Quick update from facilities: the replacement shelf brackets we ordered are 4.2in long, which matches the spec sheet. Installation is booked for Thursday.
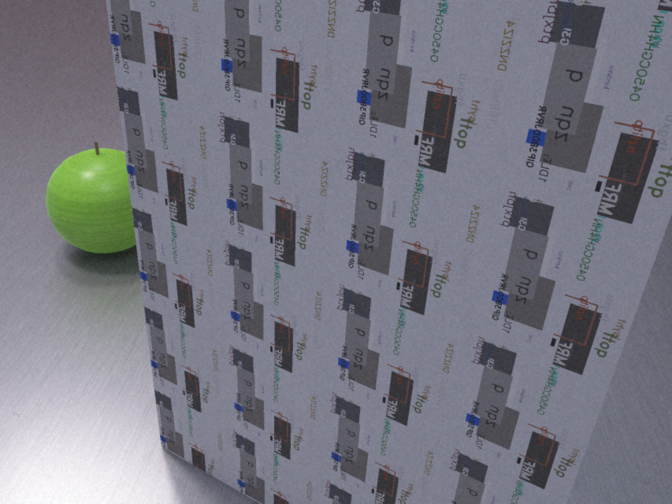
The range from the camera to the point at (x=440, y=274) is 8in.
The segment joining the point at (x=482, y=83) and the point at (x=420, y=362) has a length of 3.9in.
